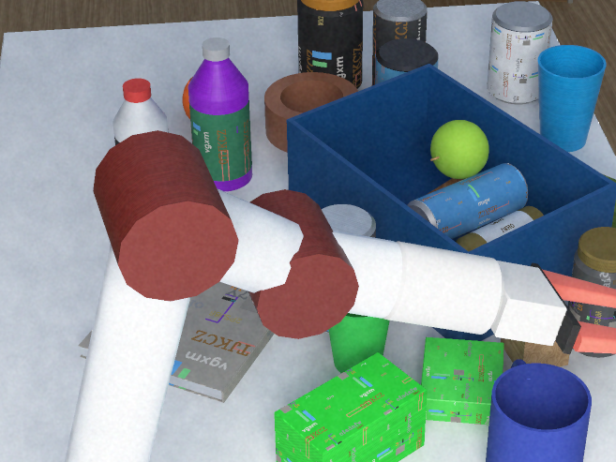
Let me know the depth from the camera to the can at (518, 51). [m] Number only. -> 1.721
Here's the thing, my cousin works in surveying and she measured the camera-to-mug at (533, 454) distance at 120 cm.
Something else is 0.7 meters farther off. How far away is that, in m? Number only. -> 1.9
